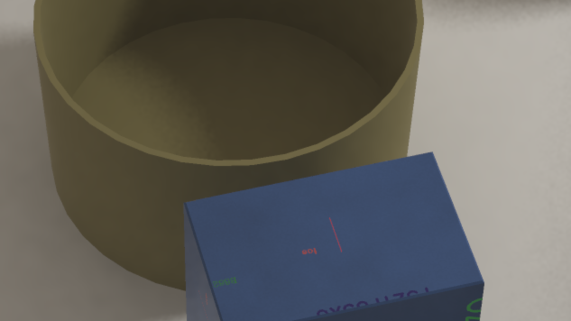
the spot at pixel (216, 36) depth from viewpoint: 48.1 inches
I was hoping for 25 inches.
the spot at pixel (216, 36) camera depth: 48.1 inches
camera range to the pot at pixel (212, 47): 48 inches
